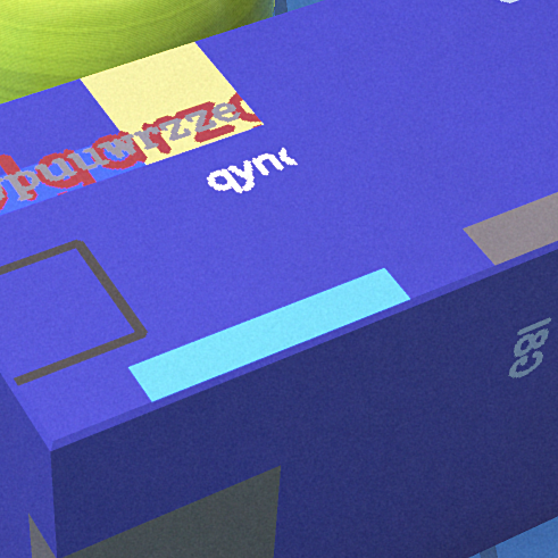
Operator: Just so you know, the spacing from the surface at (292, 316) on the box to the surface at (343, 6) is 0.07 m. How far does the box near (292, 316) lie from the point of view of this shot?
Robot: roughly 0.26 m
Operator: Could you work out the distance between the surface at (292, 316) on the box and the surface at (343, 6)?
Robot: 0.07 m
